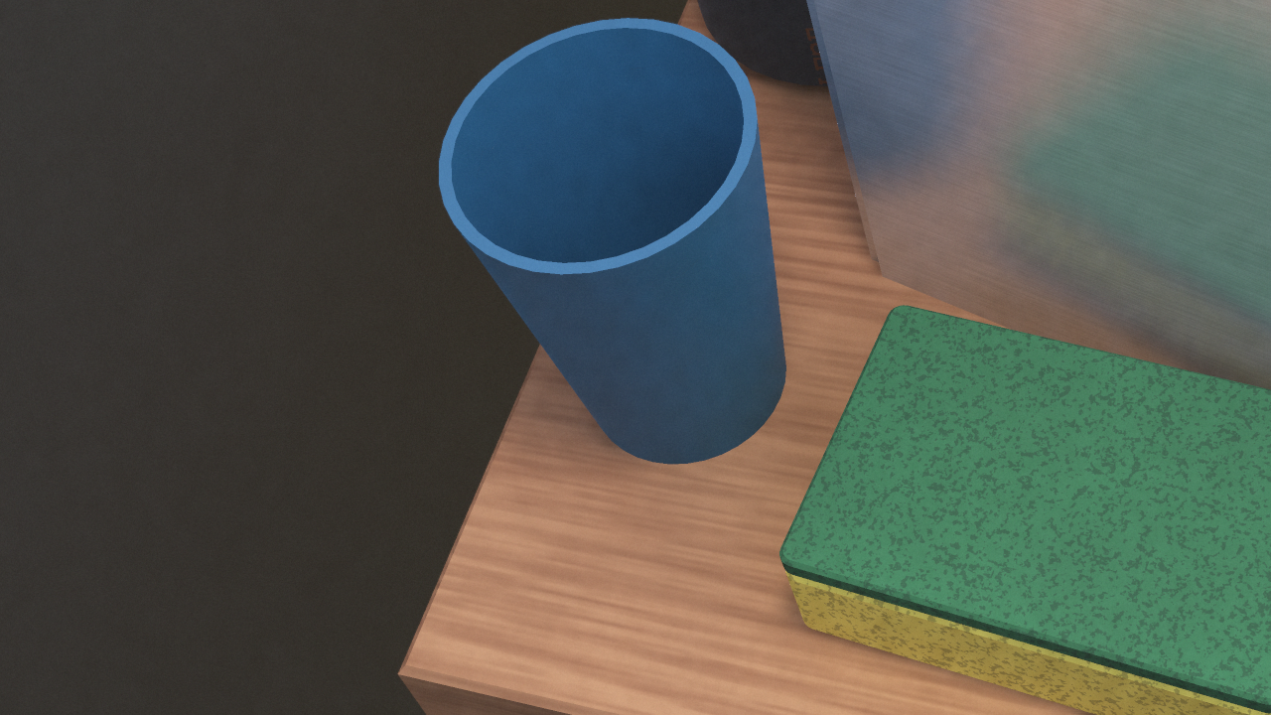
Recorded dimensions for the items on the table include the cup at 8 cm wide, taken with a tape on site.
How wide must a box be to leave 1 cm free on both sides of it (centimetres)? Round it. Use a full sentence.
It works out to 10 cm.
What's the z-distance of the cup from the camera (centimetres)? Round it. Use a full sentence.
In camera coordinates, the cup has a depth of 66 cm.
